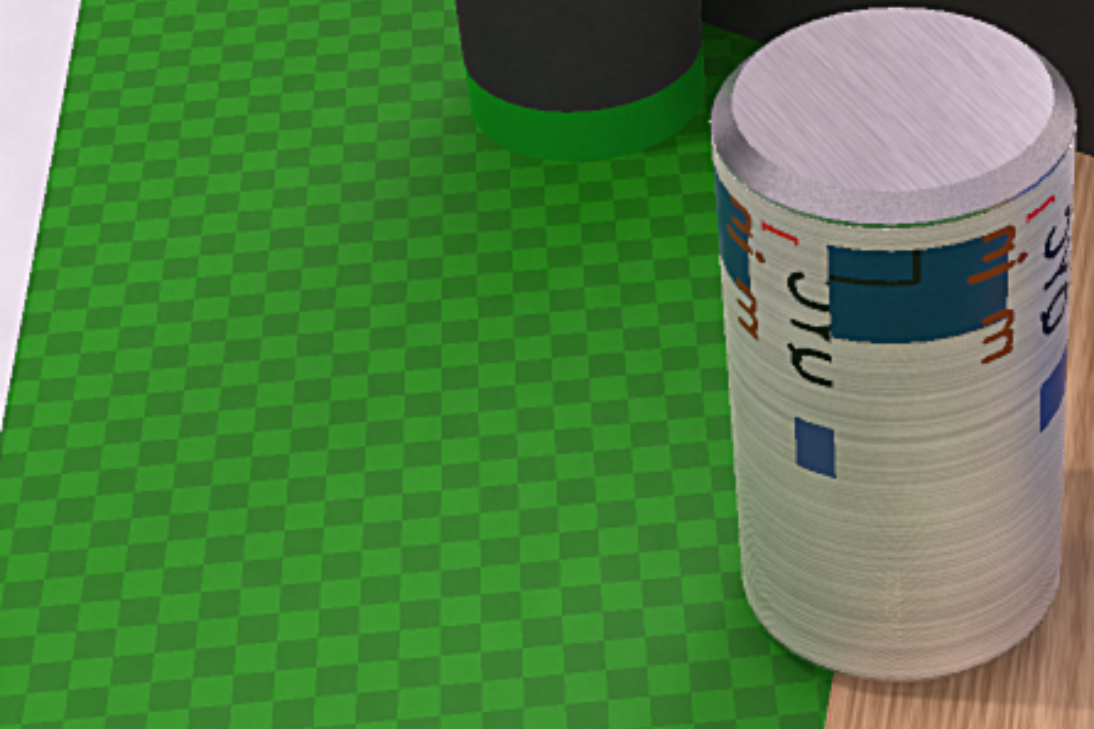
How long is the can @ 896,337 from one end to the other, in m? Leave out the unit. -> 0.132
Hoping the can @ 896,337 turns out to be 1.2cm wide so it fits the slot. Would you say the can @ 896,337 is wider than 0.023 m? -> yes
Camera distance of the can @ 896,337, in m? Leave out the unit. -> 0.497
